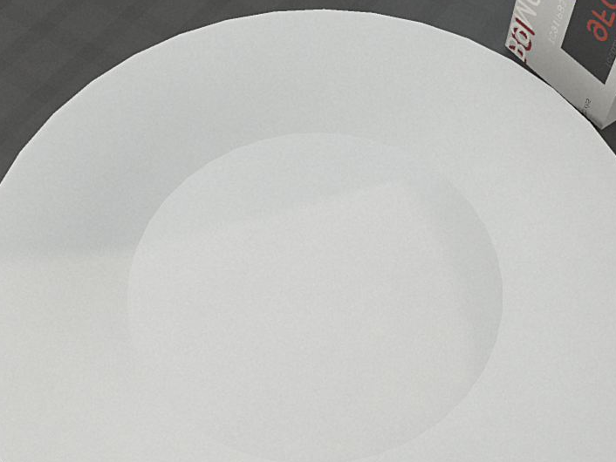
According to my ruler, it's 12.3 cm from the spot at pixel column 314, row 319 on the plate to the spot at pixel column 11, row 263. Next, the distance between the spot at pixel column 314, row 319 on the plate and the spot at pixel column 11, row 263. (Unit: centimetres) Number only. 12.3
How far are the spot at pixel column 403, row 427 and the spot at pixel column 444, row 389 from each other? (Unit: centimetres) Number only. 2.2
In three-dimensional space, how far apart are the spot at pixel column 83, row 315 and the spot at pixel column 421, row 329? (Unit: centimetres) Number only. 13.5
